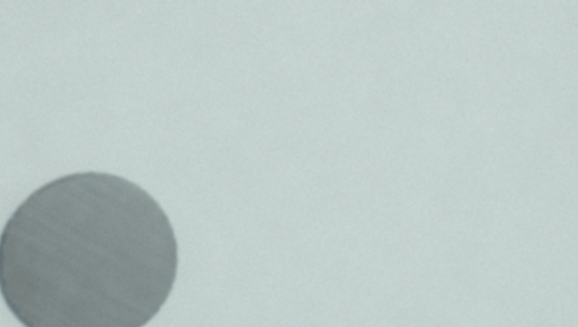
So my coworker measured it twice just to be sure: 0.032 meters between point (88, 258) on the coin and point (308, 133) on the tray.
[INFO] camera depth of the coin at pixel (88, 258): 0.153 meters
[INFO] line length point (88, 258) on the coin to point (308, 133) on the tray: 0.032 meters
